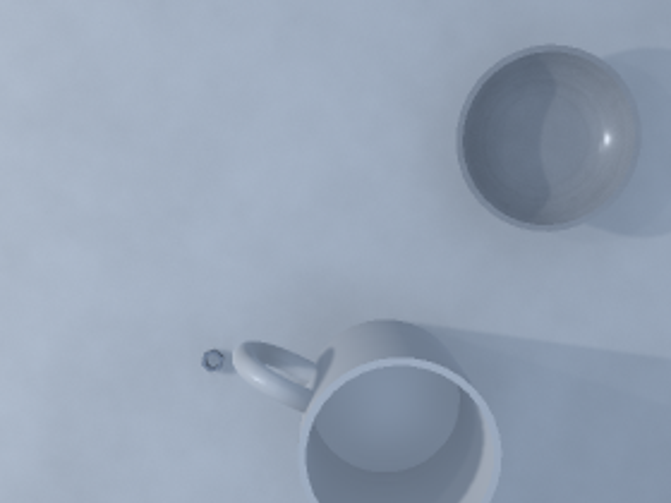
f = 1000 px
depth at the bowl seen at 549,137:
47.1 centimetres.
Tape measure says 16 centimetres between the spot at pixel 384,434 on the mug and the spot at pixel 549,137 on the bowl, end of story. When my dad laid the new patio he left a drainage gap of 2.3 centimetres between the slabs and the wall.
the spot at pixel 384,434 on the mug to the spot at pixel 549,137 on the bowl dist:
16 centimetres.
